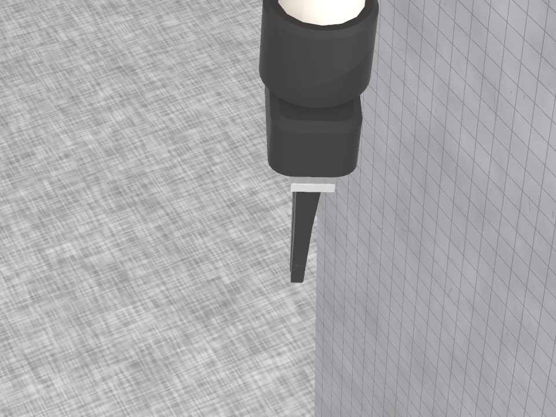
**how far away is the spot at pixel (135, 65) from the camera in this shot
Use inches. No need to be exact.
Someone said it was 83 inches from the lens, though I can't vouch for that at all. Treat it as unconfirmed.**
109 inches

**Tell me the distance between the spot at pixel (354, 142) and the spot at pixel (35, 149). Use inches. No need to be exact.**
73 inches

